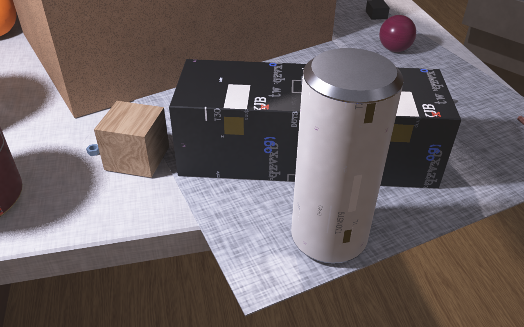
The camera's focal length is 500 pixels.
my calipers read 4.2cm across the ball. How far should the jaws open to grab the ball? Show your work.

Real size = 4.2 cm, as given
So the width is 4.2 cm.
